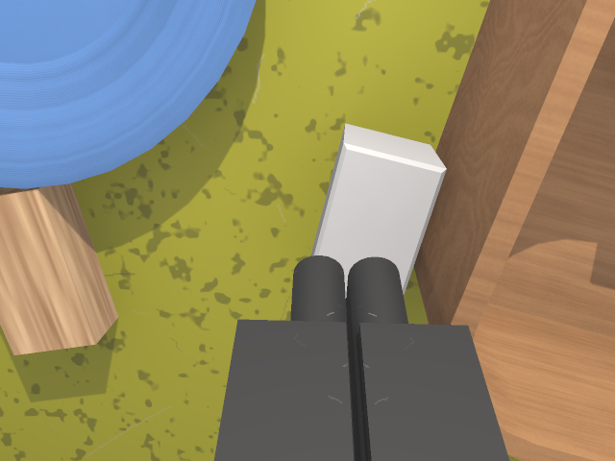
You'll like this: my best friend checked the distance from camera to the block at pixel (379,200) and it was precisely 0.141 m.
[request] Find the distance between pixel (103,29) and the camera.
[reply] around 0.161 m
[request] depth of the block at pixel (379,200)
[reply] 0.141 m
